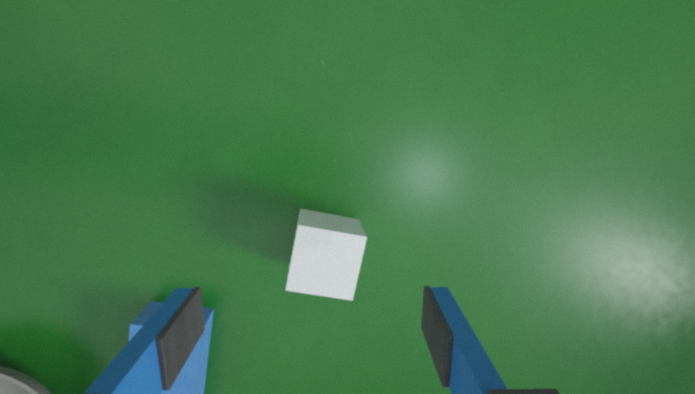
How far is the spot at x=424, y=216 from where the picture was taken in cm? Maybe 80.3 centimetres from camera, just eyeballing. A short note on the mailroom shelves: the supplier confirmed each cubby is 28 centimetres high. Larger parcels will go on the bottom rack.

Approximately 27.4 centimetres

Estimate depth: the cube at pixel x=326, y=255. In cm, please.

Approximately 22.8 centimetres

